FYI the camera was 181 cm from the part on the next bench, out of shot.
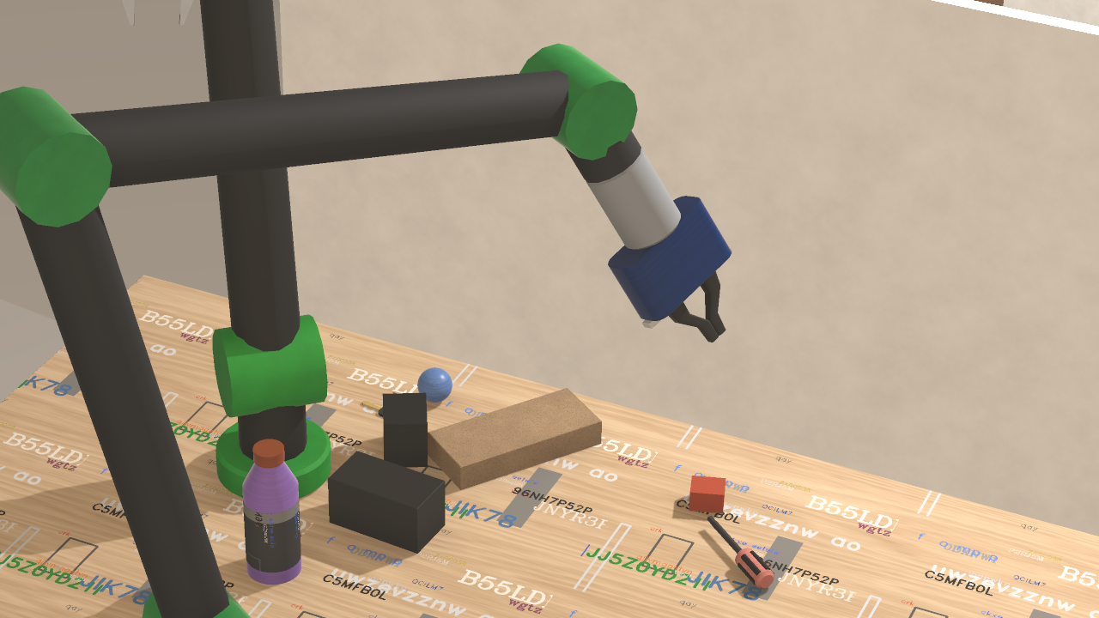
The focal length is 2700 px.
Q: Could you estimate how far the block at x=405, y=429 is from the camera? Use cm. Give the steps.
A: Actual size ~ 4.5 cm
Edges: (383, 430), (427, 430)
Size in pixels = 427 - 383 = 44 px
Distance = focal length * actual size / size in pixels = 2700 * 4.5 / 44 = 276.1 cm
